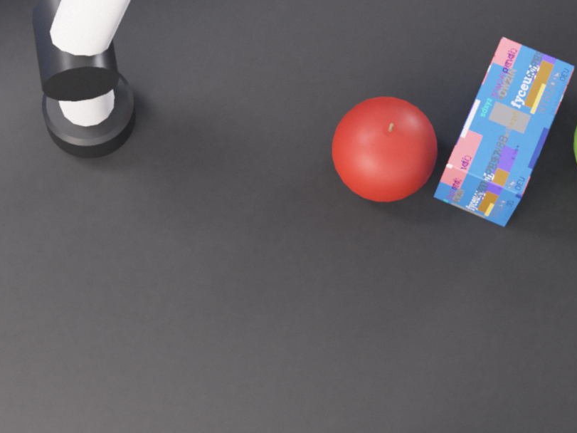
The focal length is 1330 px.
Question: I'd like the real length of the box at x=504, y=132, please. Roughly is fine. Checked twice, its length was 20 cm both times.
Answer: 20 cm

